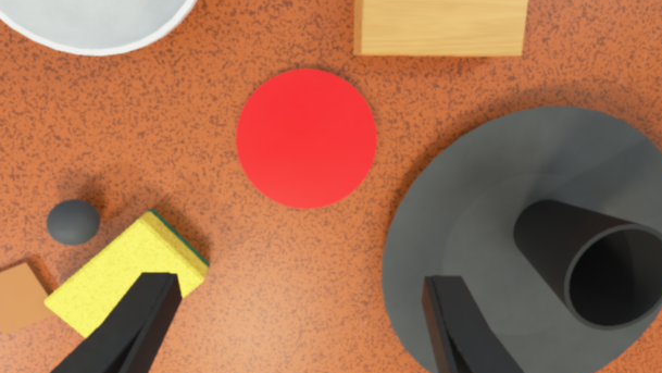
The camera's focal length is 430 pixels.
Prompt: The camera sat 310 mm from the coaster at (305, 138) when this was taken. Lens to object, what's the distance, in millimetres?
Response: 310 mm

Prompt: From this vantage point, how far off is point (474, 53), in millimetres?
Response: 271 mm

